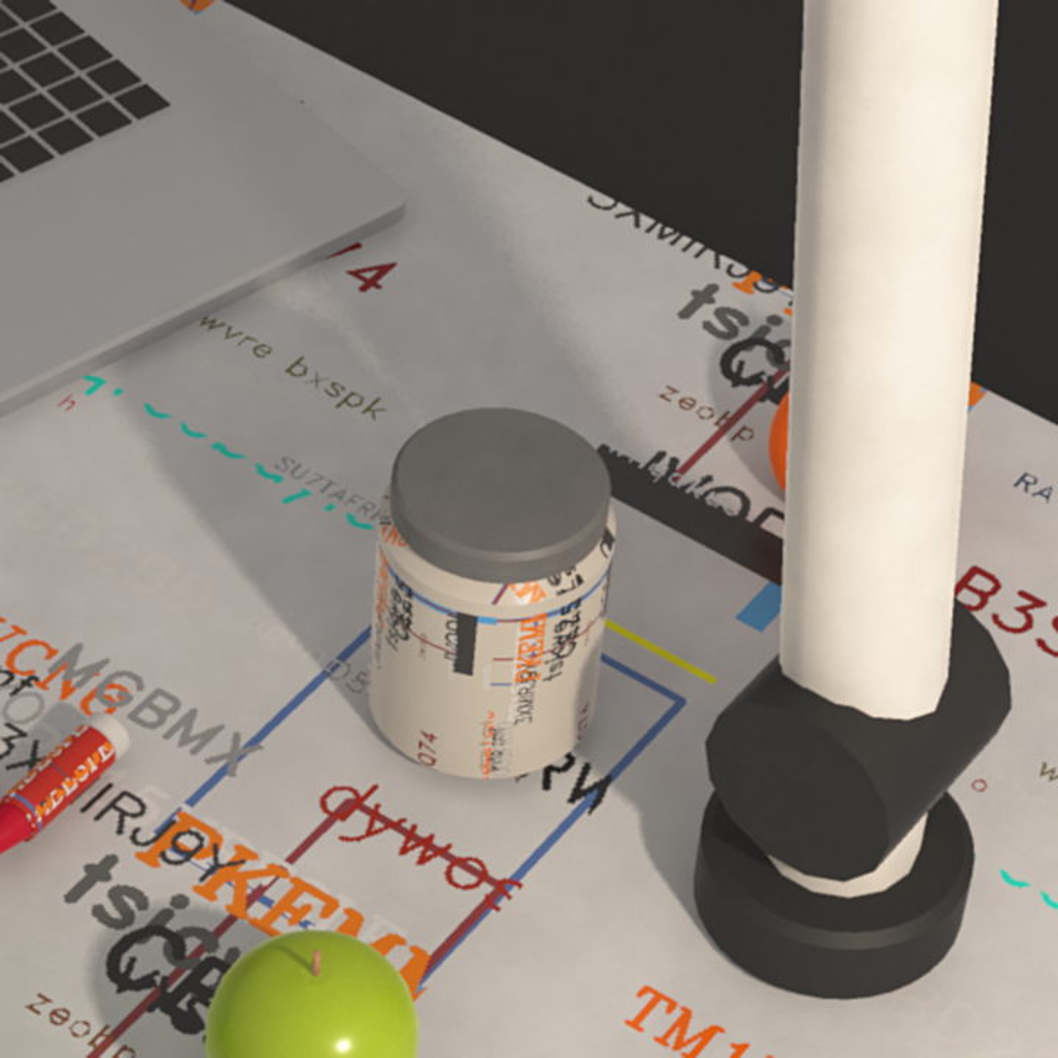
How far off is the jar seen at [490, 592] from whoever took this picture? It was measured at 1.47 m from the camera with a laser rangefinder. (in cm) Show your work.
Depth = 147.0 cm (as stated)
So the depth is 147.0 cm.
